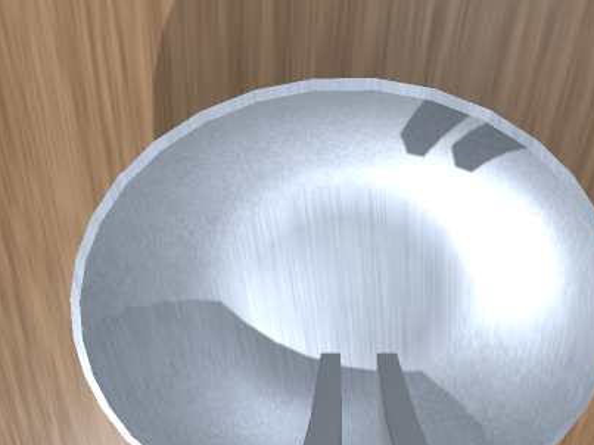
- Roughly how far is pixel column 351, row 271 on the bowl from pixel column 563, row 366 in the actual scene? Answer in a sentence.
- Measured point to point, pixel column 351, row 271 on the bowl and pixel column 563, row 366 are 0.086 meters apart.
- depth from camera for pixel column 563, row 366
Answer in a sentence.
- The scene depth at pixel column 563, row 366 is 0.162 meters.
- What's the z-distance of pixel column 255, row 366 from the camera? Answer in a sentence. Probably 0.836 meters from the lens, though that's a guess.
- Seen from the camera, pixel column 255, row 366 lies at a depth of 0.203 meters.
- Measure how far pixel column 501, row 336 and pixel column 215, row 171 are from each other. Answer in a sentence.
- A straight line from pixel column 501, row 336 to pixel column 215, row 171 would be 0.128 meters long.
